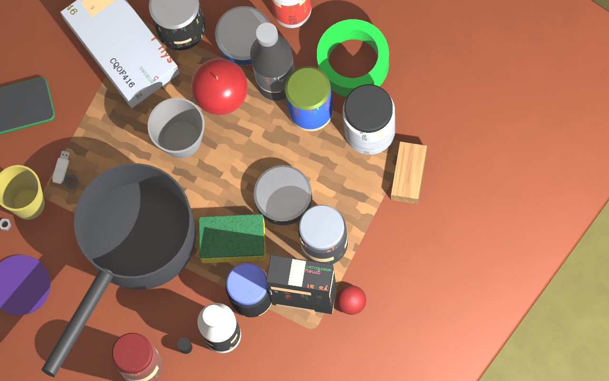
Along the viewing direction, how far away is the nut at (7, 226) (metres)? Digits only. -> 3.12
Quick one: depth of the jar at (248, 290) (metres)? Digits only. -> 2.99
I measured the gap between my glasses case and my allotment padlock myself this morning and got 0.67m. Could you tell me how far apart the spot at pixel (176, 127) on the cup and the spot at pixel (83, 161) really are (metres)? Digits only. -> 0.15
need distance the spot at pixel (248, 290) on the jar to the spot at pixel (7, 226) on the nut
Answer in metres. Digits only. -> 0.39
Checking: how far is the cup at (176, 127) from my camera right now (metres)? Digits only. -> 3.15
